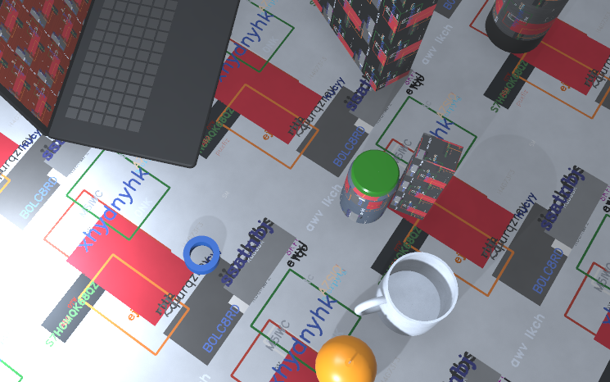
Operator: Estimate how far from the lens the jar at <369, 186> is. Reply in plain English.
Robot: About 103.3 cm from the camera.
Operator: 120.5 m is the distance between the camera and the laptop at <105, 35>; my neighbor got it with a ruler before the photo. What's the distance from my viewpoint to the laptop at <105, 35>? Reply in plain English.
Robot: It looks closer to 120.5 cm, so I'd double-check that 120.5 m.
